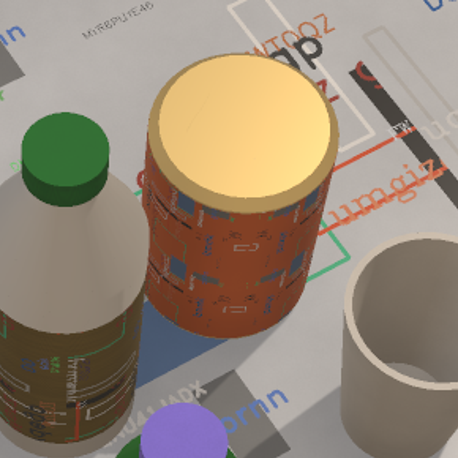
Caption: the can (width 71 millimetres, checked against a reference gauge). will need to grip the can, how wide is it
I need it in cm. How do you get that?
Real size ≈ 7.1 cm, as given
So the width is 7.1 cm.
